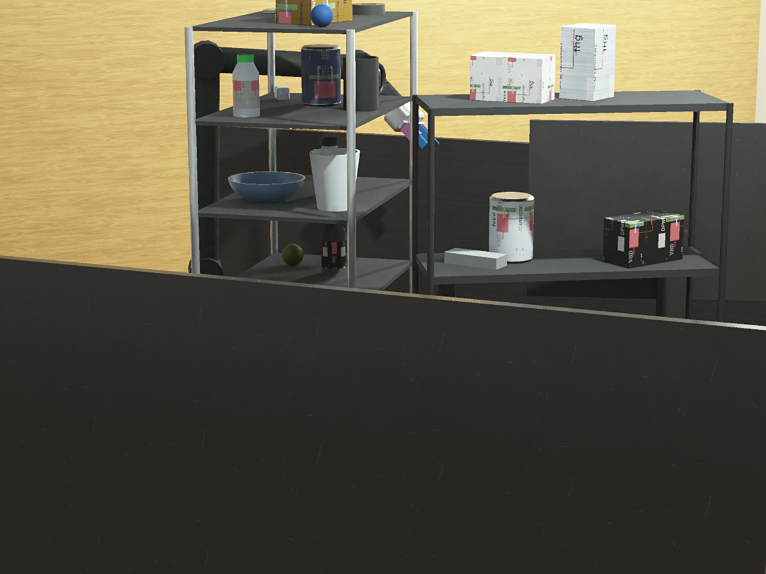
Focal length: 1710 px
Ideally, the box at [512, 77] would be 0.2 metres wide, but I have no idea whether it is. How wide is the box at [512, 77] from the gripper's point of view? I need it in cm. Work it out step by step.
Depth ≈ 276.2 cm
Endpoints: (511, 101), (513, 53)
Apparent span = √((513 - 511)² + (101 - 53)²) = 48 px
Actual span = depth × apparent span / focal length = 276.2 × 48 / 1710 = 7.8 cm
